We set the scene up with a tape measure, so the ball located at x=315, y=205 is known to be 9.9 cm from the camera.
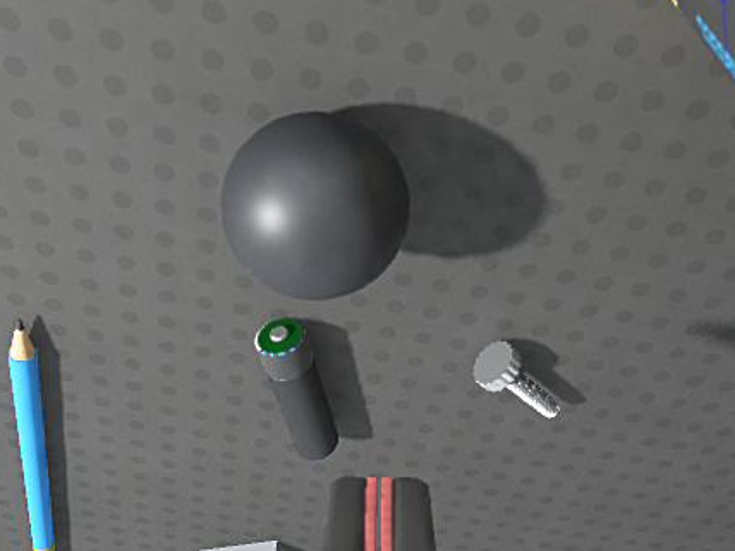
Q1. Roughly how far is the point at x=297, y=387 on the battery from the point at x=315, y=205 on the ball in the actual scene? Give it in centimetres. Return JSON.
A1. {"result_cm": 6.4}

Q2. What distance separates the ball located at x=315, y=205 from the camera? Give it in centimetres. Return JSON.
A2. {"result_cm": 9.9}

